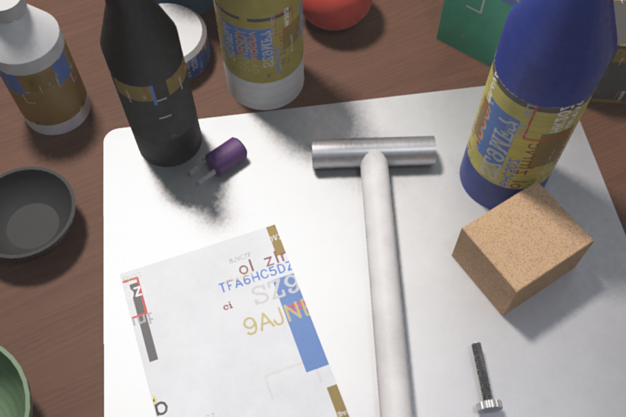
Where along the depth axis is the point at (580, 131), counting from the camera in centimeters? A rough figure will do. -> 69
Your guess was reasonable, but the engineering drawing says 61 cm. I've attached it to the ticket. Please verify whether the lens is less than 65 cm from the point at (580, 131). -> Yep.
